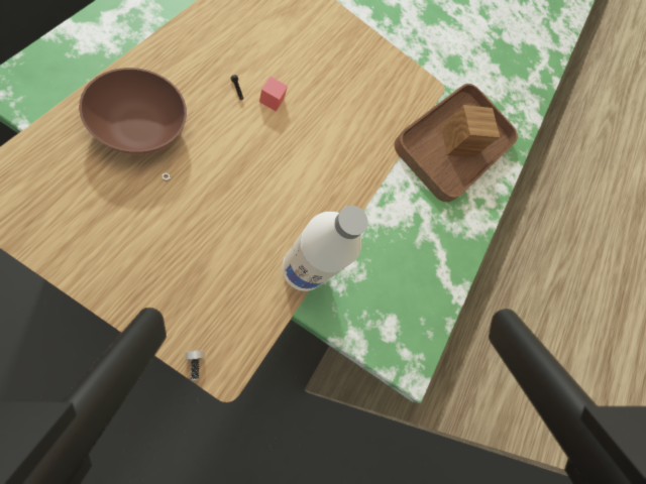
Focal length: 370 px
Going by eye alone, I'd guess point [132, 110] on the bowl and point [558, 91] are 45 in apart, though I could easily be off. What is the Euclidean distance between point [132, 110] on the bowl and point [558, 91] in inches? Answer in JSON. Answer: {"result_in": 41.1}
